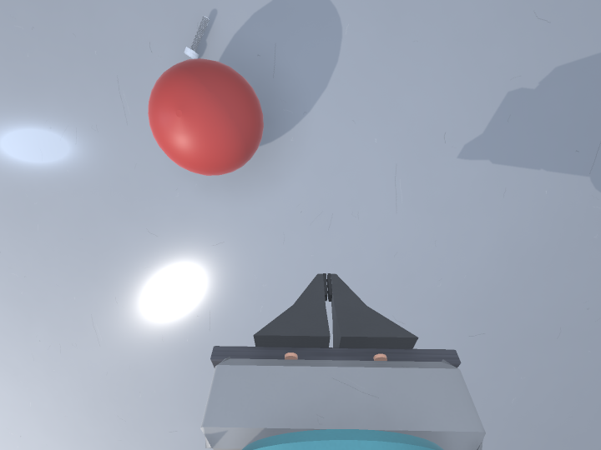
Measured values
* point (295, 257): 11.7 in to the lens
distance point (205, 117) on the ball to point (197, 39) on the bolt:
4.5 in
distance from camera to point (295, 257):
11.7 in
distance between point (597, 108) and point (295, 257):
11.2 in
